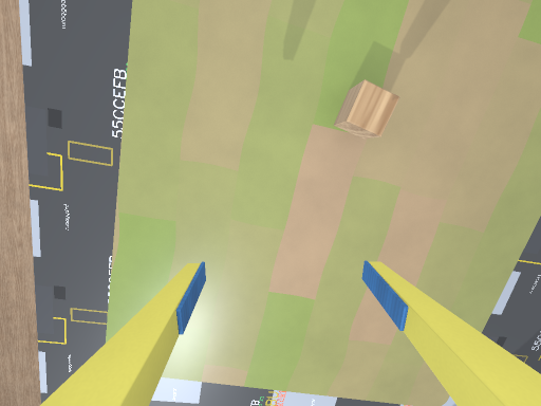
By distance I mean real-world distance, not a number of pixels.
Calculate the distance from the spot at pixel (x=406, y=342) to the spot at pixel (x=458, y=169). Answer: Roughly 0.192 meters in a straight line.
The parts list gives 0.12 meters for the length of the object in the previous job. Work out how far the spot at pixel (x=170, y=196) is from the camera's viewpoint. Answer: The spot at pixel (x=170, y=196) sits about 0.194 meters away.
